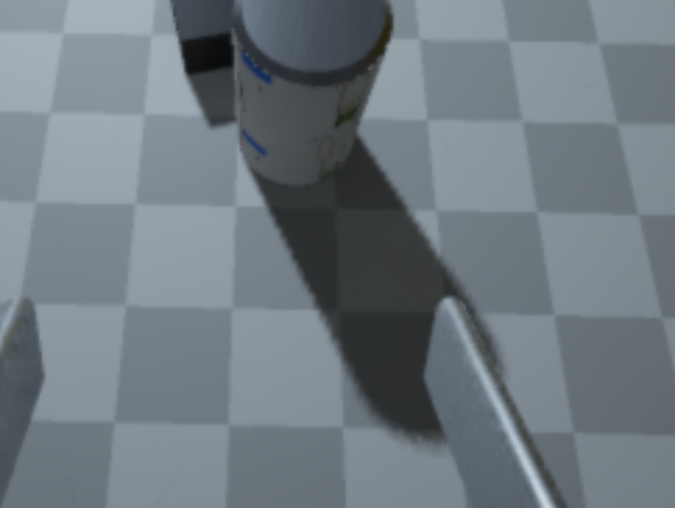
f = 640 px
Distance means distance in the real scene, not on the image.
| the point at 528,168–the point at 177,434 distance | 24 cm |
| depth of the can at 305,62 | 24 cm |
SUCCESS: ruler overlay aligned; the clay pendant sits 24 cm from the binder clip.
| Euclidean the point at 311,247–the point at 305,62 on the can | 13 cm |
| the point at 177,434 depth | 32 cm |
